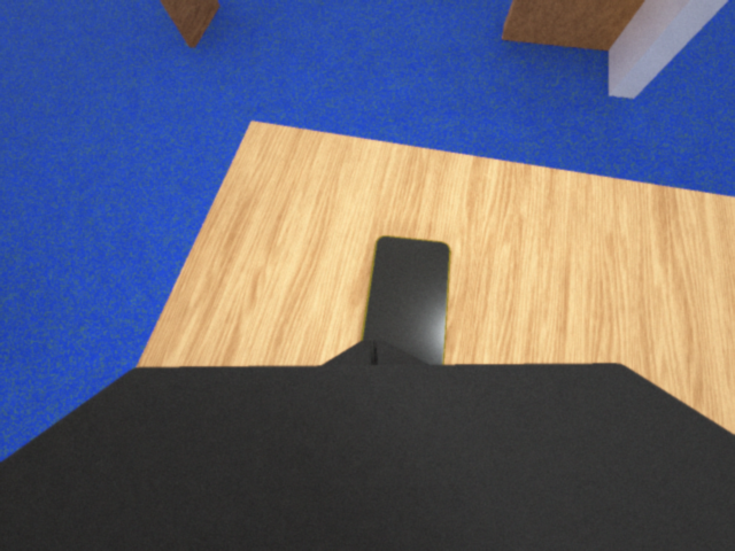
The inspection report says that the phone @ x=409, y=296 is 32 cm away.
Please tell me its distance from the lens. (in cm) 32
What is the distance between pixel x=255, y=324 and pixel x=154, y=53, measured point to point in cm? 266.6
